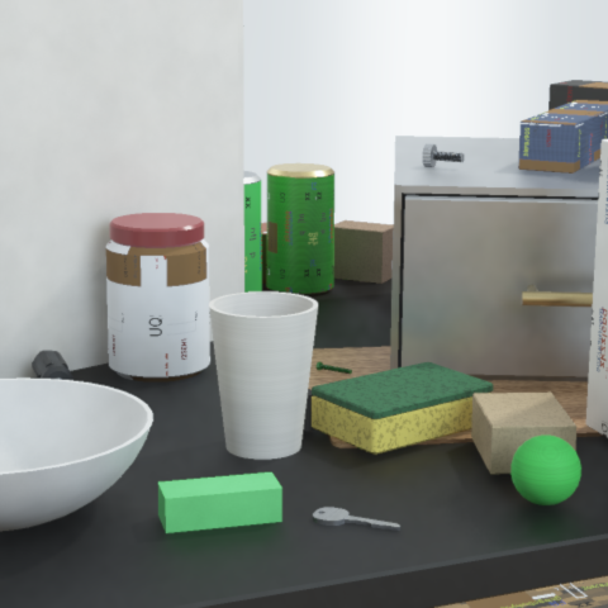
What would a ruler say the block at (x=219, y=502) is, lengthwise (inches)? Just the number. 2.8
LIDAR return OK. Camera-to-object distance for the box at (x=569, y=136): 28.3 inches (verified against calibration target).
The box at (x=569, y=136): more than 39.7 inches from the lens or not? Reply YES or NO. NO.
